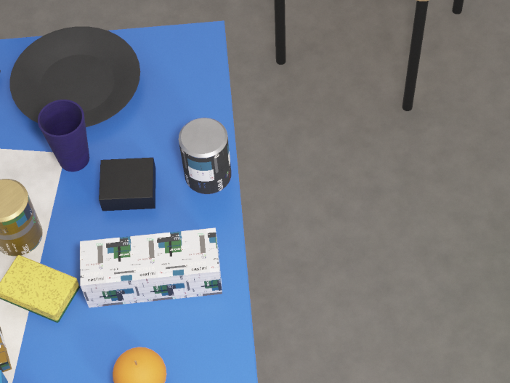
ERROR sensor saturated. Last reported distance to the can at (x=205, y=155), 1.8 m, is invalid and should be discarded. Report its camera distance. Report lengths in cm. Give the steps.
Actual size ≈ 12.3 cm
Opposite edges: (200, 117), (209, 193)
Size in the image = √((209 − 200)² + (193 − 117)²) = 77 px
Focal length ≈ 1060 px
Distance = focal length × actual size ÷ size in the image = 1060 × 12.3 ÷ 77 = 169.3 cm
